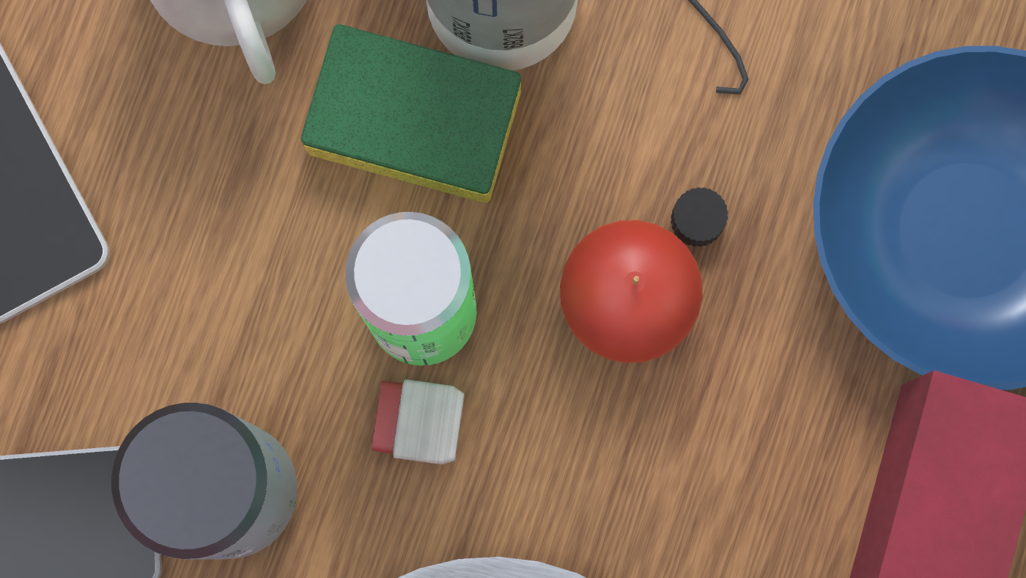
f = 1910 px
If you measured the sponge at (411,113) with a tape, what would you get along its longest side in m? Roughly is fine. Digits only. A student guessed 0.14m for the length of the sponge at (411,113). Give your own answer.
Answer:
0.1
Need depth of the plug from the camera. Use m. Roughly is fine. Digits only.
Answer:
0.92
